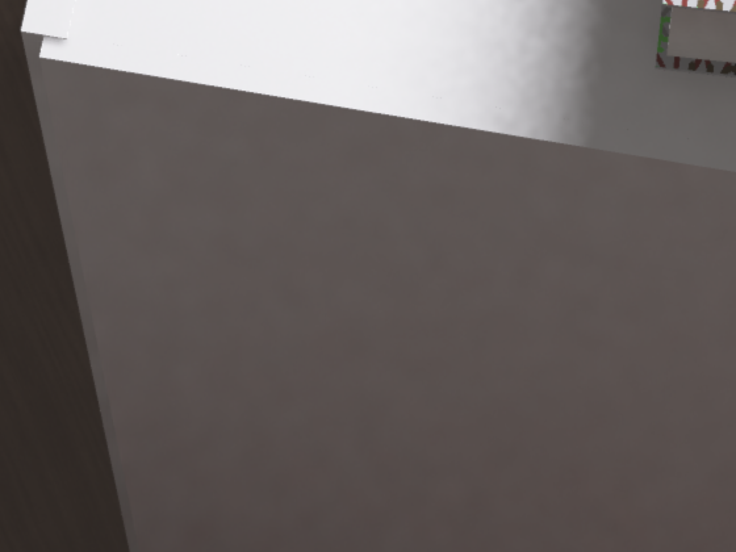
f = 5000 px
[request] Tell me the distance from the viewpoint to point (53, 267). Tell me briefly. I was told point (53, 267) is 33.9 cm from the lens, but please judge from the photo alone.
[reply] 116.5 cm.
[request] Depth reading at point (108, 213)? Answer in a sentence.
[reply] The depth is 82.9 cm.
